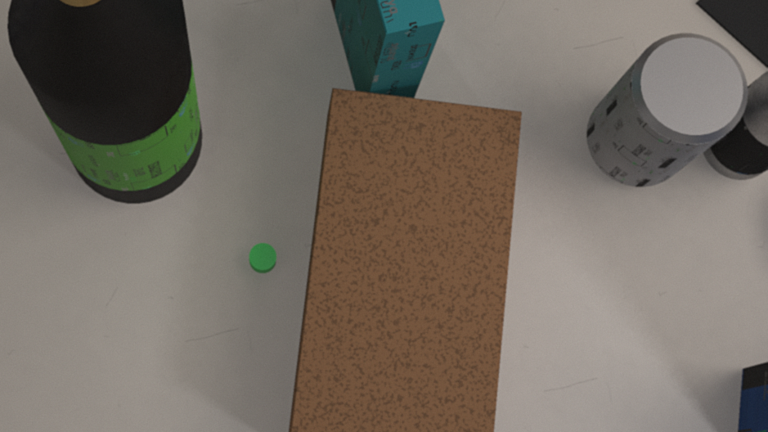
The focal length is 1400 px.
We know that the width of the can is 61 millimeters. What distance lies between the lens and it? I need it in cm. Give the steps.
Physical size = 6.1 cm (as stated)
Edges: (626, 71), (704, 149)
Size in the image = sqrt((704 - 626)**2 + (149 - 71)**2) = 110 px
Depth = focal length * physical size / size in the image = 1400 * 6.1 / 110 = 77.6 cm
